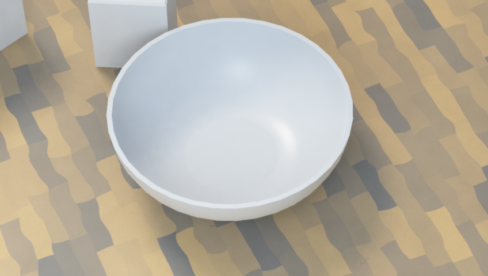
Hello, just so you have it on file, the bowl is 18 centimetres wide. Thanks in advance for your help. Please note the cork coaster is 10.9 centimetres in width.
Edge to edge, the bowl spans 18 centimetres.
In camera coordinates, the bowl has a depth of 127 centimetres.
